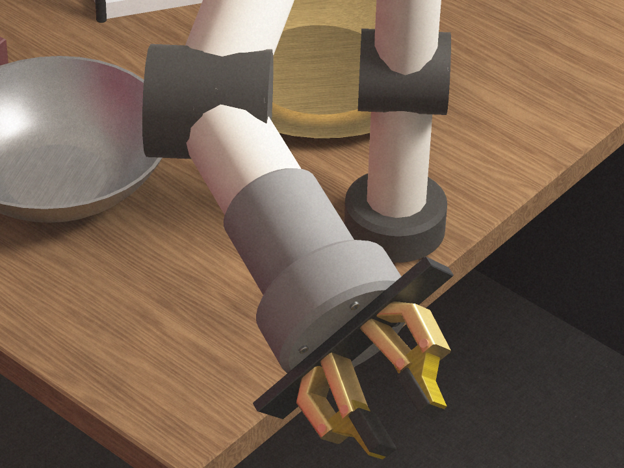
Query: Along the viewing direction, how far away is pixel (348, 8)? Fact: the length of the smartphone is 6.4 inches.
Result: 73.1 inches.
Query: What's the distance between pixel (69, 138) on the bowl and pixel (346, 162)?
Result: 8.8 inches.
